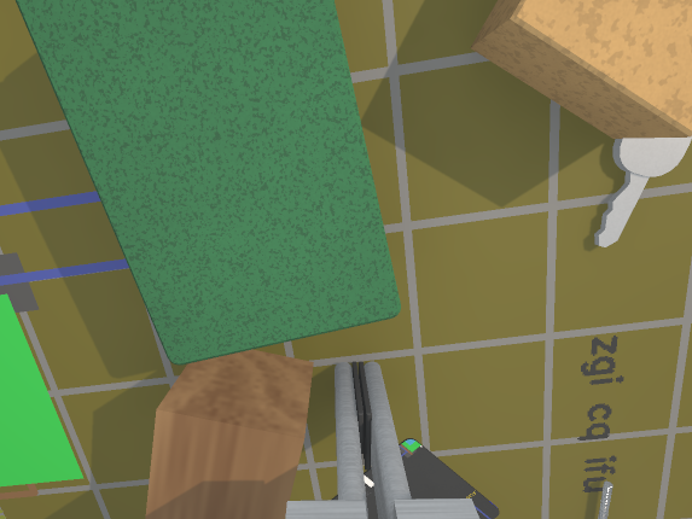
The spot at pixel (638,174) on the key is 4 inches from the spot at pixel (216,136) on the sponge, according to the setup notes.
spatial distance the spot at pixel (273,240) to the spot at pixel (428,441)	4 inches
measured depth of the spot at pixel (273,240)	3 inches
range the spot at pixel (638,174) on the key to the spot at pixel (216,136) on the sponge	4 inches
